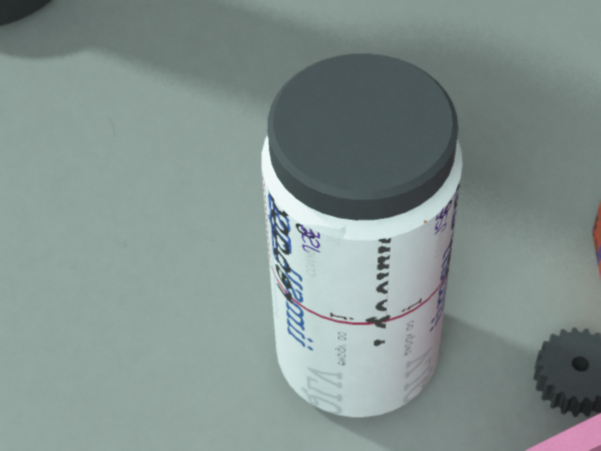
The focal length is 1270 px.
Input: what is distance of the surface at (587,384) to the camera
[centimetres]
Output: About 50.5 cm.
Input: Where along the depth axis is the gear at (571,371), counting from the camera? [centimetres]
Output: About 50.9 cm.
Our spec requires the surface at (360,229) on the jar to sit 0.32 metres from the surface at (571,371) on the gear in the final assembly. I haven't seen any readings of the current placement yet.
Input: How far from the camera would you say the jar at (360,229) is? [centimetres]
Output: About 40.6 cm.
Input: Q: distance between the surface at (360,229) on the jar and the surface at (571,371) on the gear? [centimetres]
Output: About 14.7 cm.
